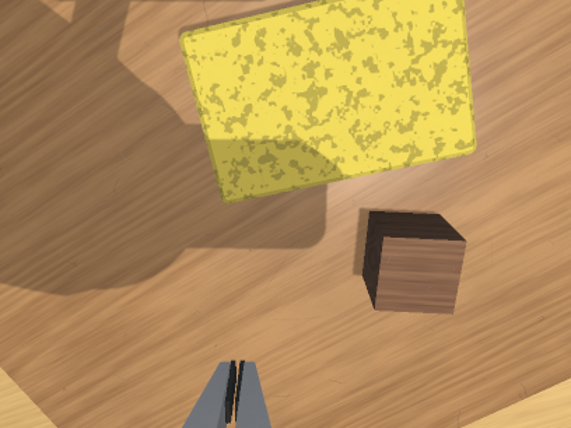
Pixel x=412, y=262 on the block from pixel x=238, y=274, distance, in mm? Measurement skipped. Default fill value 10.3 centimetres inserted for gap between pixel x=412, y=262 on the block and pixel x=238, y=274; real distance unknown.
84
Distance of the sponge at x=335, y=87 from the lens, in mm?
170
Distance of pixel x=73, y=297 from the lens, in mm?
228
